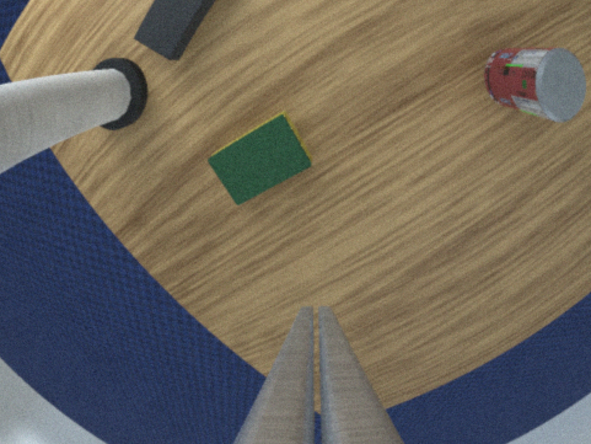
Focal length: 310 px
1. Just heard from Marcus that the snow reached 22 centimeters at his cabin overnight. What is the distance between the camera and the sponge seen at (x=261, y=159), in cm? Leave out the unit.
32.9
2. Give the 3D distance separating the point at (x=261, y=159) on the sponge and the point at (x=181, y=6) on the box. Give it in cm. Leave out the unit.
18.9
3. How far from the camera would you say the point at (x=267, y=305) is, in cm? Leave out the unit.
46.6
